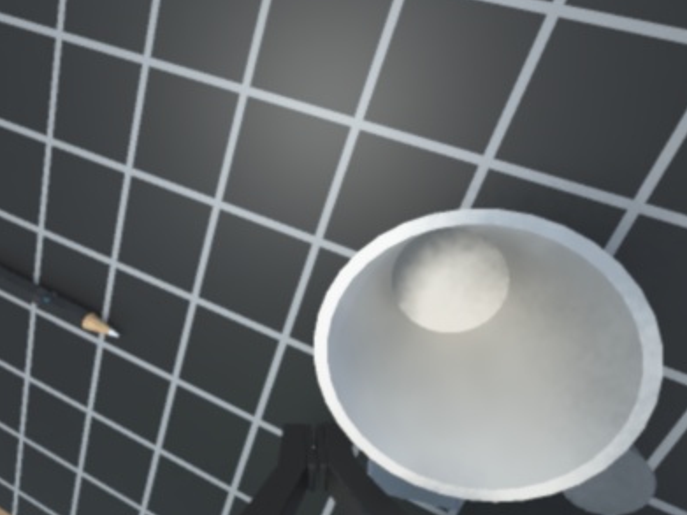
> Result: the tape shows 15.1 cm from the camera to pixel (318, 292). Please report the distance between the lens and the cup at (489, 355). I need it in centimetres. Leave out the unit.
12.4
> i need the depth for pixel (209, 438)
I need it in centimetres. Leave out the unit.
17.3
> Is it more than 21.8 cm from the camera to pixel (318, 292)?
no
